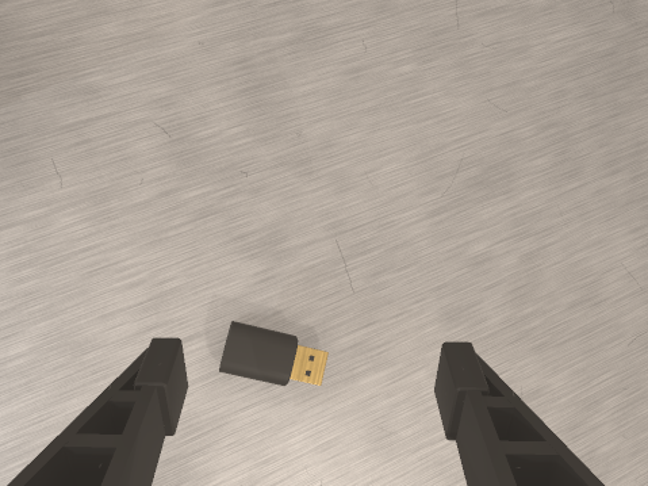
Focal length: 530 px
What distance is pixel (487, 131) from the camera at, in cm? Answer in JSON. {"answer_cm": 22.3}
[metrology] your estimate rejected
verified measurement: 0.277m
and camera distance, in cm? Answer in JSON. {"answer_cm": 27.7}
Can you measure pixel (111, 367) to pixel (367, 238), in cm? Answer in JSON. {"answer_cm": 12.8}
